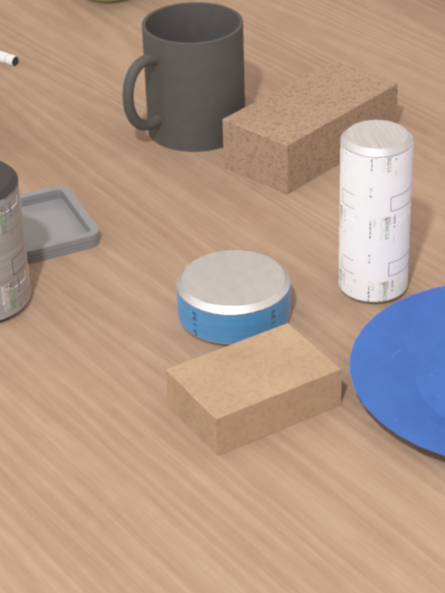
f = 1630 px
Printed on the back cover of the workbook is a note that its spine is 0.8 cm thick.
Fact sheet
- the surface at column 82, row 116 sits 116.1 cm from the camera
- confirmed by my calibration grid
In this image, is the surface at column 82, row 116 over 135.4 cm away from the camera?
No.

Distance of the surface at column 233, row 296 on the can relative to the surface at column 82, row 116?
Roughly 29.7 cm.

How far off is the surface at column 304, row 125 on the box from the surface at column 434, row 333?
Roughly 20.7 cm.

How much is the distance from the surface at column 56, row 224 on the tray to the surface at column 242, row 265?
Roughly 15.1 cm.

